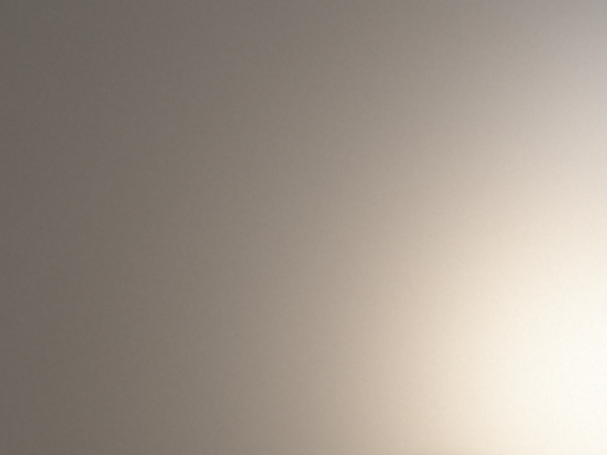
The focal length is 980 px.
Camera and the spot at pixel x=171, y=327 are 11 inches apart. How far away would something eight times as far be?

88 inches

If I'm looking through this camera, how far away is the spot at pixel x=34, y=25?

Approx. 11.4 inches

